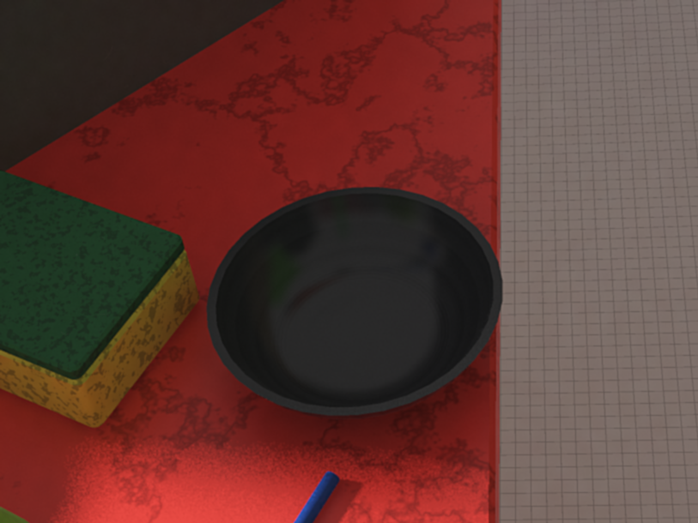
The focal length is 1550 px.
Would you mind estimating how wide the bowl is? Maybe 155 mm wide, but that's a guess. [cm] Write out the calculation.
Distance ≈ 49.0 cm
Edges: (207, 303), (501, 303)
Size in the image = 501 - 207 = 294 px
Physical size = distance × size in the image / focal length = 49.0 × 294 / 1550 = 9.3 cm
